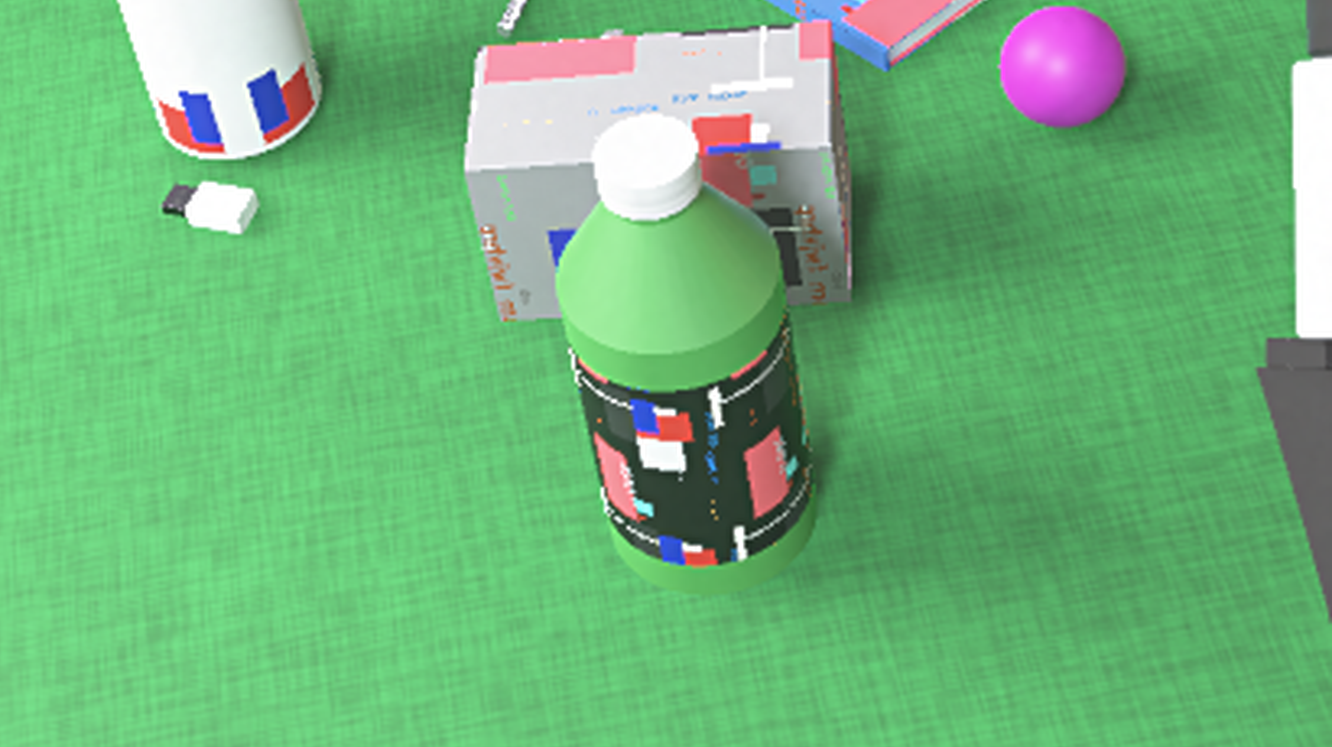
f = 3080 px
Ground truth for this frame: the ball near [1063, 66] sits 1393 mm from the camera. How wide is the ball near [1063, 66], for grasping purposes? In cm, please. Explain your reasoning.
Distance = 139.3 cm (your figure)
Edge pixels: (1002, 66), (1122, 66)
Span in the image = 1122 - 1002 = 120 px
True span = distance * span in the image / focal length = 139.3 * 120 / 3080 = 5.4 cm
